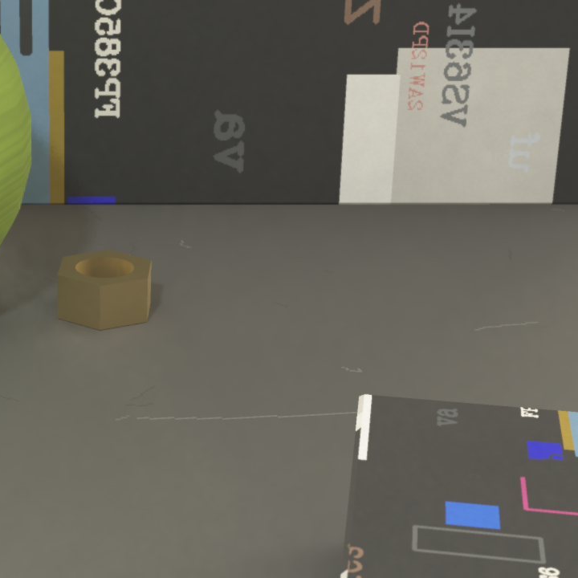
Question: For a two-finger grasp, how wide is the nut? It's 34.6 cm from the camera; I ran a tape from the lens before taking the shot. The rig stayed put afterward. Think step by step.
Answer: Distance from the camera = 34.6 cm (given)
Edges: (57, 290), (150, 290)
Apparent size = 150 − 57 = 93 px
Focal length ≈ 1640 px
Real size = distance from the camera × apparent size / focal length = 34.6 × 93 / 1640 = 2.0 cm
